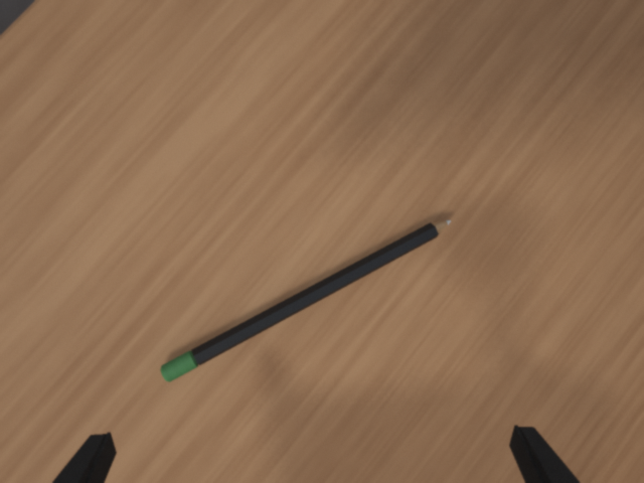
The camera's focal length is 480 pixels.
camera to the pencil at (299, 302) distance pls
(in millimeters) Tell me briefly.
The range from the camera to the pencil at (299, 302) is 209 mm.

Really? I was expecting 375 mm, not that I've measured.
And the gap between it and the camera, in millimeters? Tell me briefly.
The pencil at (299, 302) has a depth from the camera of 209 mm.

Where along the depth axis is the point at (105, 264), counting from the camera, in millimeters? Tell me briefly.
Seen from the camera, the point at (105, 264) lies at a depth of 197 mm.

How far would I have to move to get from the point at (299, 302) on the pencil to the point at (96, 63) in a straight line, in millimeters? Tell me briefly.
From the point at (299, 302) on the pencil to the point at (96, 63) it is 128 mm.

